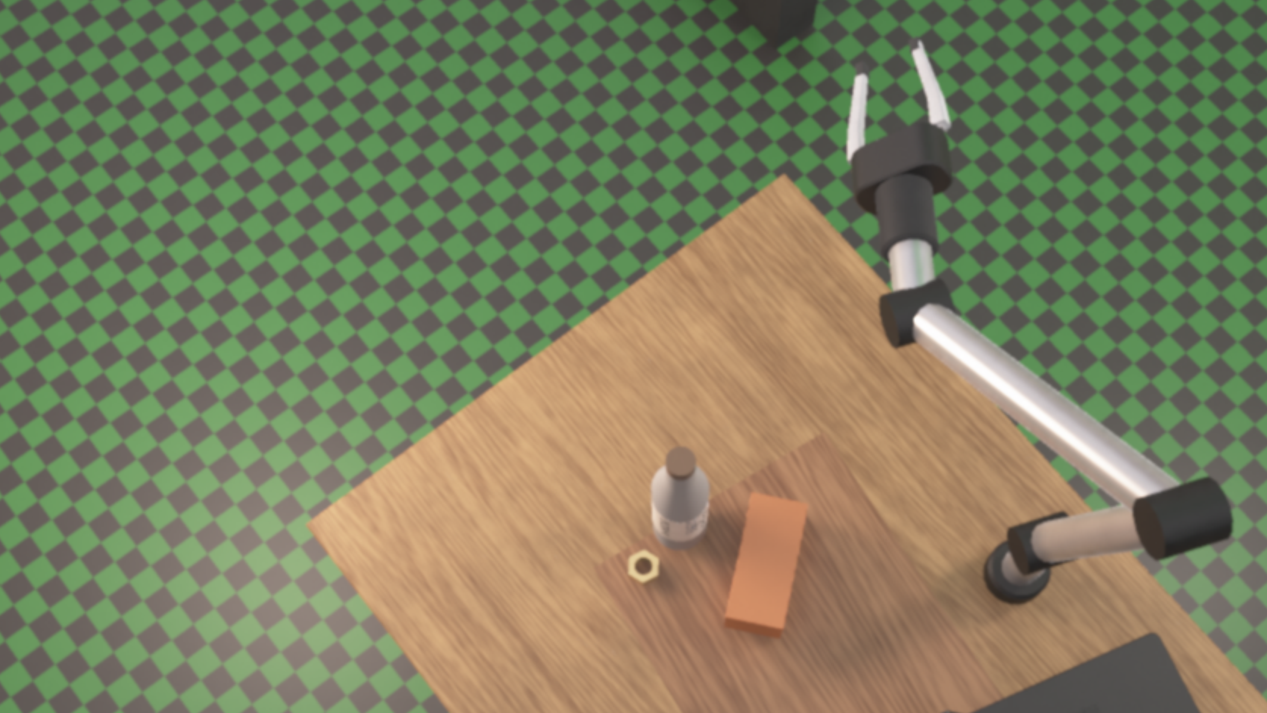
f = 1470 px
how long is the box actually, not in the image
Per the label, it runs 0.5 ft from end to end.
0.5 ft

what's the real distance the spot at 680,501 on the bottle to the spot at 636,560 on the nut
0.5 ft

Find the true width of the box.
0.2 ft

